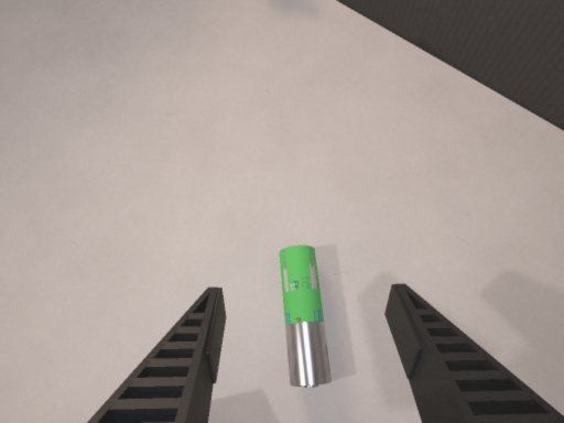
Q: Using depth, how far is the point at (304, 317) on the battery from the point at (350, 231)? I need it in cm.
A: Roughly 6.5 cm.
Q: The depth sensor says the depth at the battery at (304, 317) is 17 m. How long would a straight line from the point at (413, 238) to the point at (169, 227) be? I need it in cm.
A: Roughly 15.6 cm.
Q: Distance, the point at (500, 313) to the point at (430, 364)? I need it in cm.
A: Roughly 12.1 cm.
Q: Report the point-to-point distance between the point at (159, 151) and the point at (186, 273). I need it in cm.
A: Roughly 9.6 cm.
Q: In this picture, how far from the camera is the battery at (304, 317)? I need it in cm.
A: About 16.7 cm, going by the photo. Is 17 m a typo?
